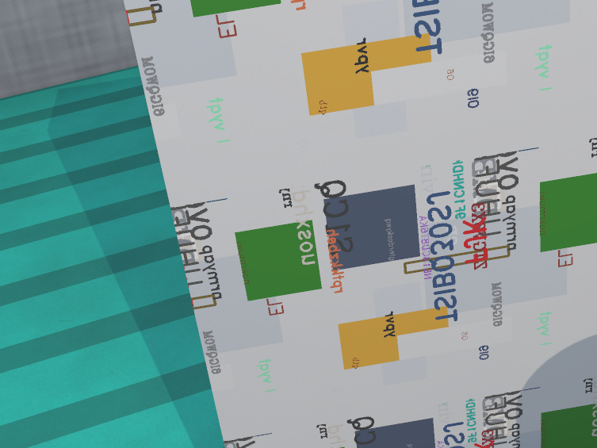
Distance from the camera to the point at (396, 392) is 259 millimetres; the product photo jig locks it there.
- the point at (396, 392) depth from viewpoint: 259 millimetres
